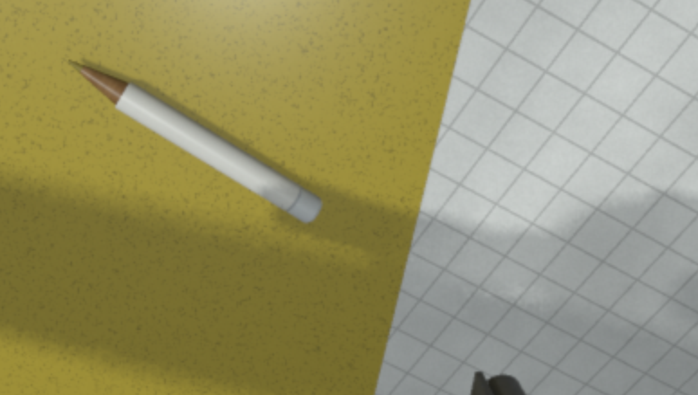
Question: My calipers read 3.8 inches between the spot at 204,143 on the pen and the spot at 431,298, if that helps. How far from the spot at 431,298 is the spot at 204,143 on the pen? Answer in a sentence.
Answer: The vector from the spot at 204,143 on the pen to the spot at 431,298 has a length of 3.8 inches.

